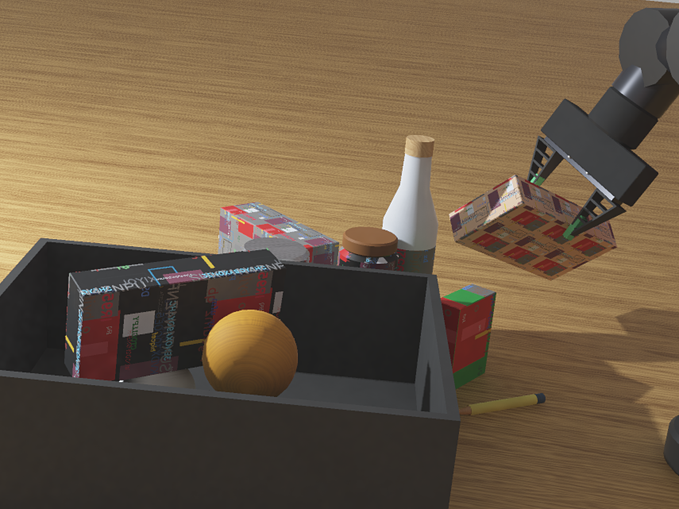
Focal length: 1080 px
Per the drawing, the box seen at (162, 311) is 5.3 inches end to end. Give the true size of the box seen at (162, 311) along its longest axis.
5.3 inches.
